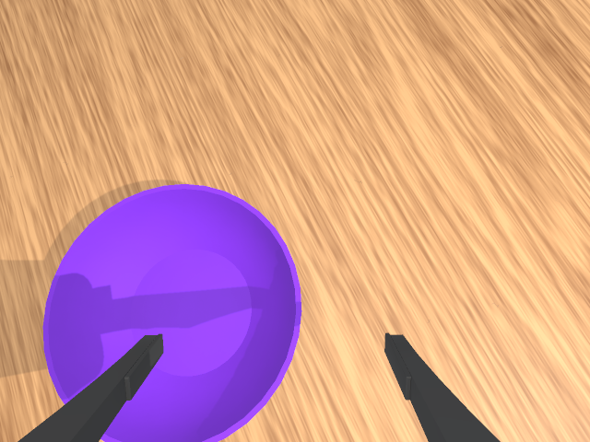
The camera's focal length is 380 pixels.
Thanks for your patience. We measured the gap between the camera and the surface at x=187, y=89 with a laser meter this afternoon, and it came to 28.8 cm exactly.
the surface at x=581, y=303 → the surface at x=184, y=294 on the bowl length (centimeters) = 24
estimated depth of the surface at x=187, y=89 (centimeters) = 28.8
